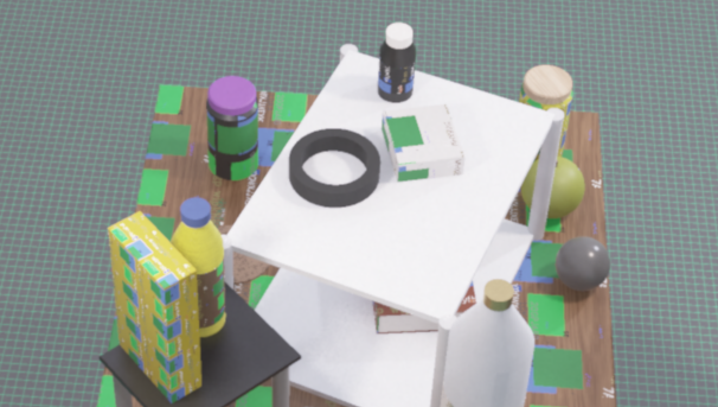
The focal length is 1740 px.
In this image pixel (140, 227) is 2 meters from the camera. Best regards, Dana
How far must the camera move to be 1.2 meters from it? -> 0.8 meters.
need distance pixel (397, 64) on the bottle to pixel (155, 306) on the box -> 0.56 meters.
